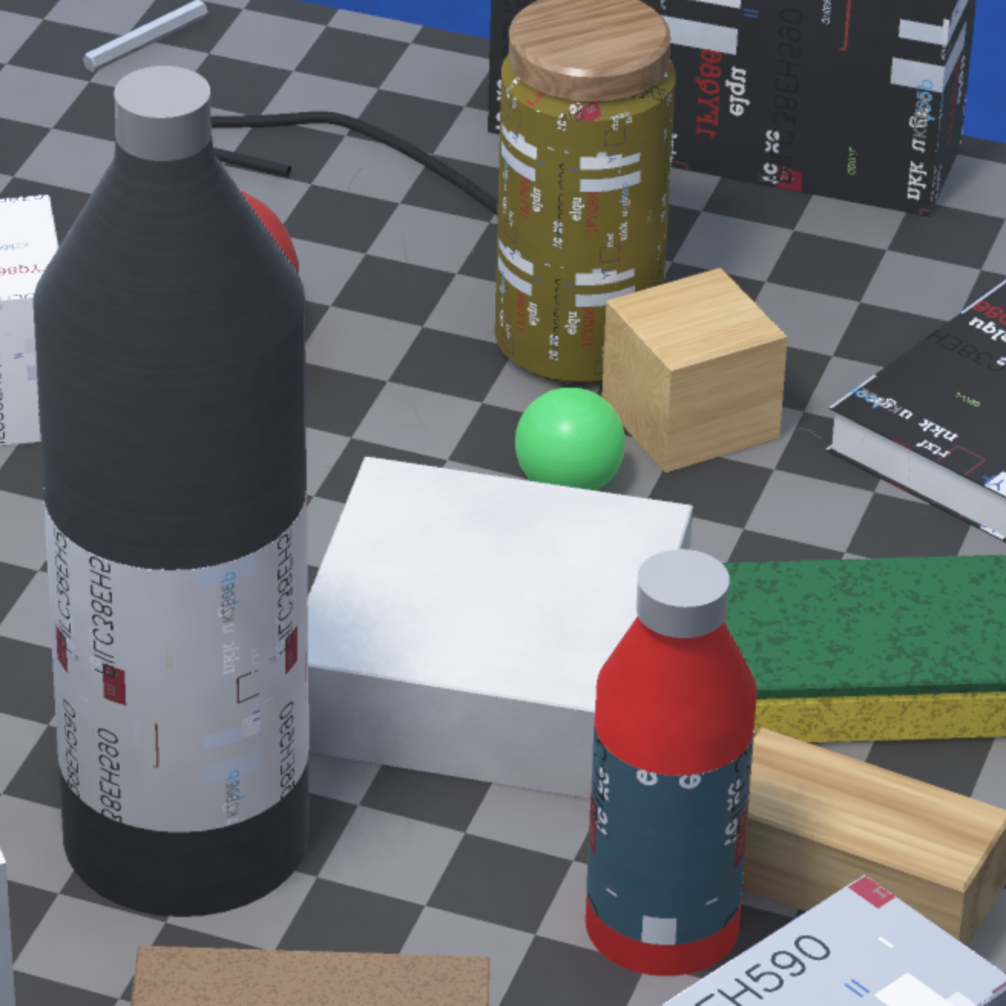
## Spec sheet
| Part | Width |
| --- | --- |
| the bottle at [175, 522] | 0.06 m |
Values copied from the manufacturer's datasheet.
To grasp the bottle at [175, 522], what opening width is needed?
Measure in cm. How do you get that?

True size = 6.0 cm, as given
No estimate is needed, so the answer is 6.0 cm.
